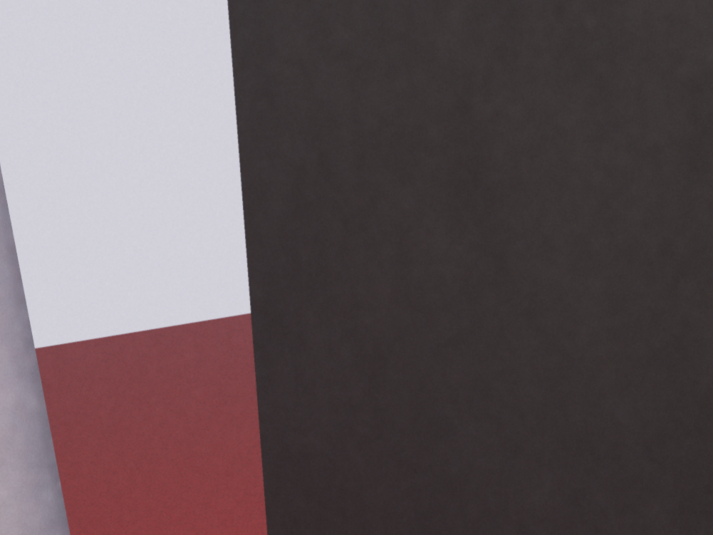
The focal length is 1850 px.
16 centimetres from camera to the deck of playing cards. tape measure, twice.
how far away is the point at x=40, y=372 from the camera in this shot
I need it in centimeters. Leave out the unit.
507.5

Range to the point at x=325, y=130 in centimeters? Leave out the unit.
96.7

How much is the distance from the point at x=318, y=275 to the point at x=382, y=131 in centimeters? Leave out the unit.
12.1

